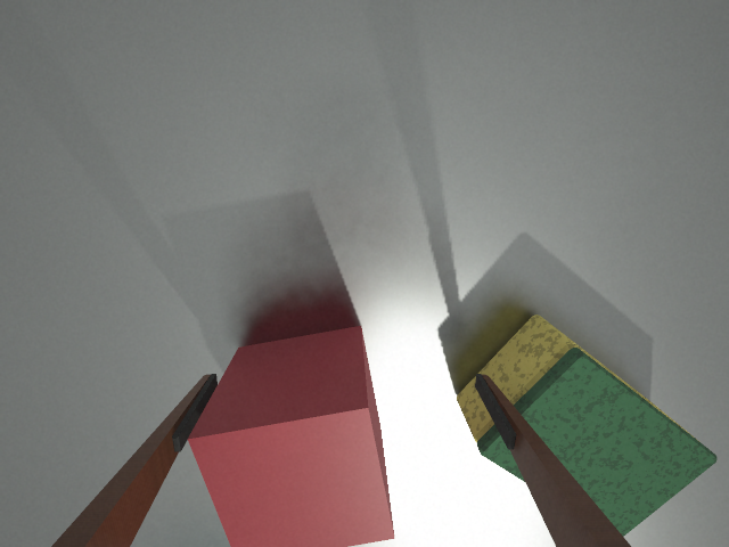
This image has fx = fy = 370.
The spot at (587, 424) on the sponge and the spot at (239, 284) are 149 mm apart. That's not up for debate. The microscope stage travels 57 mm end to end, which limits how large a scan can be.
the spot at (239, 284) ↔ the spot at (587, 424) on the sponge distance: 149 mm
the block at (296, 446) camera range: 115 mm
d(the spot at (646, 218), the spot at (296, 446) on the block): 164 mm
